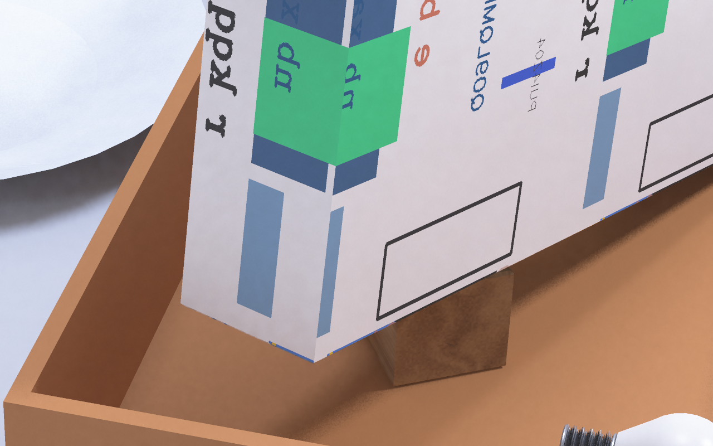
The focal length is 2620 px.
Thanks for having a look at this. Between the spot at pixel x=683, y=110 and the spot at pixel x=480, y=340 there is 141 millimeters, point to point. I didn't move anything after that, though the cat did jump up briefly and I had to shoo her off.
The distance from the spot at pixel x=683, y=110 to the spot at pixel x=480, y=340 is 141 millimeters.
